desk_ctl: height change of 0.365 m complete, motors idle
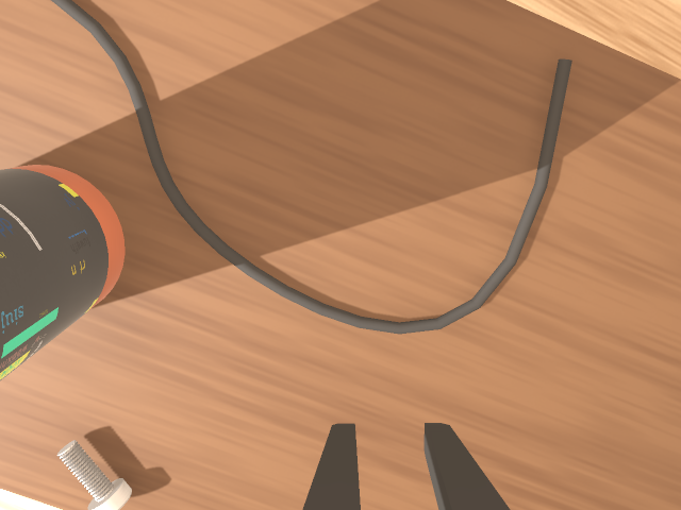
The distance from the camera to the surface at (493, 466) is 0.224 m.
